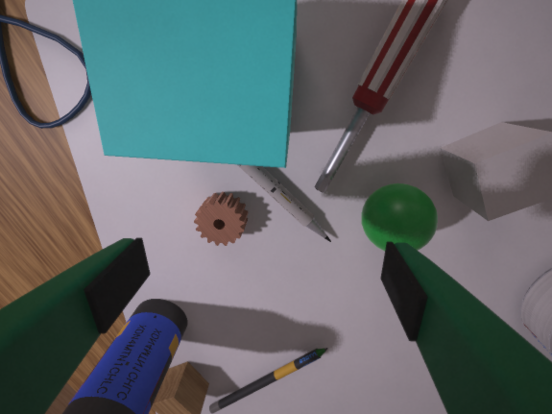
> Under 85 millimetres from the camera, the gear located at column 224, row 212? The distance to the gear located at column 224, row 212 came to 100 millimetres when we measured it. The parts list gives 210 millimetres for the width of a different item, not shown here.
nope
